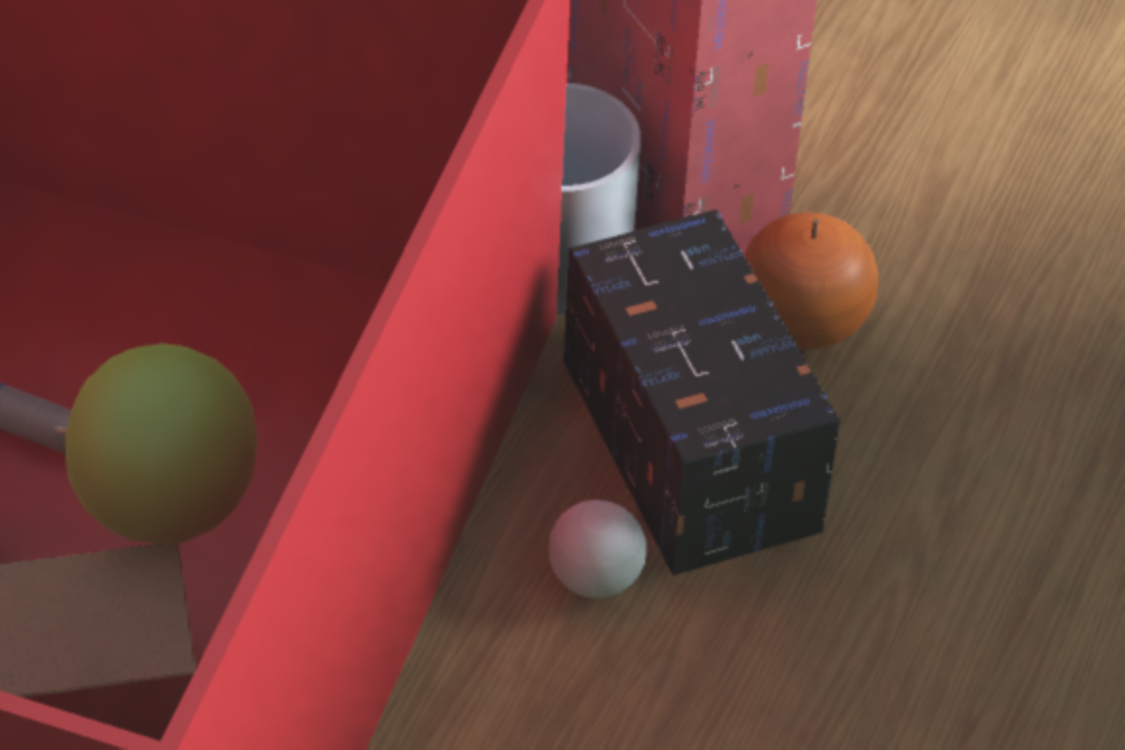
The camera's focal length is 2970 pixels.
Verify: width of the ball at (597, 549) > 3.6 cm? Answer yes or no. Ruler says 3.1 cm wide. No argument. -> no
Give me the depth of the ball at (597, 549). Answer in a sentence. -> The ball at (597, 549) has a depth from the camera of 96.5 cm.
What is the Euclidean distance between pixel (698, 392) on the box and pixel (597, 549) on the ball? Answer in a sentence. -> Taking depth into account, pixel (698, 392) on the box and pixel (597, 549) on the ball are 6.1 cm apart.
